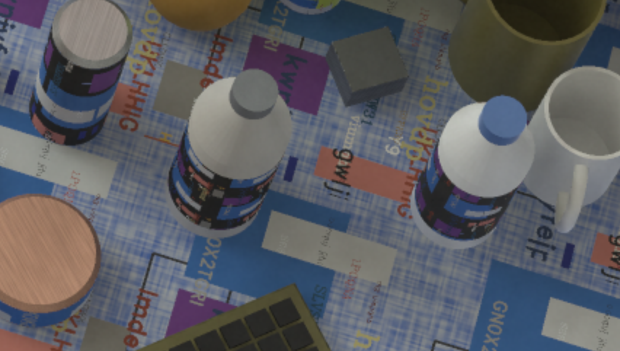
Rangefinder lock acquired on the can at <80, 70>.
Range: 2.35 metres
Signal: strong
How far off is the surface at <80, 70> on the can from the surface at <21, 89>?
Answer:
approximately 0.12 metres
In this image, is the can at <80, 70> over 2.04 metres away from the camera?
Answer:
yes
